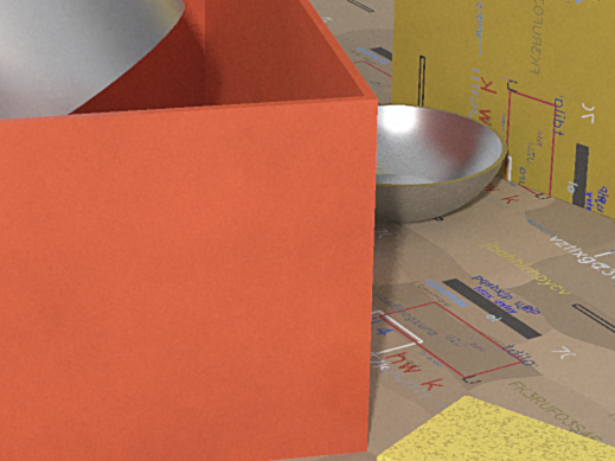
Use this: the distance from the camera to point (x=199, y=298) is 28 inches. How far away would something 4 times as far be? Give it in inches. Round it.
112 inches
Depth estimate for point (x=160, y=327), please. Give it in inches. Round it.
approximately 28 inches
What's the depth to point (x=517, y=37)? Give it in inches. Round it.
approximately 37 inches
